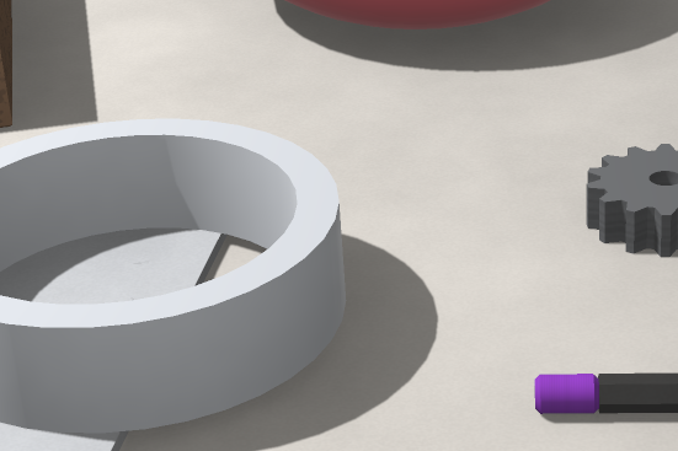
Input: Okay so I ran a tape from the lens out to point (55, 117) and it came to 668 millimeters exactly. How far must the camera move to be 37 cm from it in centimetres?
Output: 29.8
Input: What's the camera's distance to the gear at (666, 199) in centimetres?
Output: 55.2
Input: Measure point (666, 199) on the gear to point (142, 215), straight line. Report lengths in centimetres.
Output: 16
